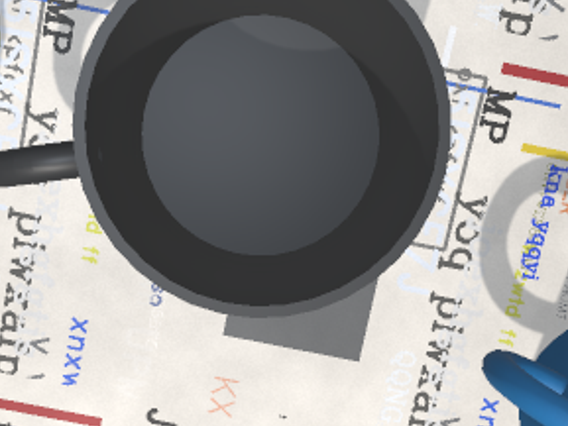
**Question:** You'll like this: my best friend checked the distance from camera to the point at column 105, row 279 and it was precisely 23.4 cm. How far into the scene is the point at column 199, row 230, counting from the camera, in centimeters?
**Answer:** The depth of the point at column 199, row 230 is 23 cm.

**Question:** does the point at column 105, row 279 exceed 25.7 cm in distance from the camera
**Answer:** No.

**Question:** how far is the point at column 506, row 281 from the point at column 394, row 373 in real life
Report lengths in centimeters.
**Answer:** Straight-line distance, the point at column 394, row 373 to the point at column 506, row 281: 4.6 cm.

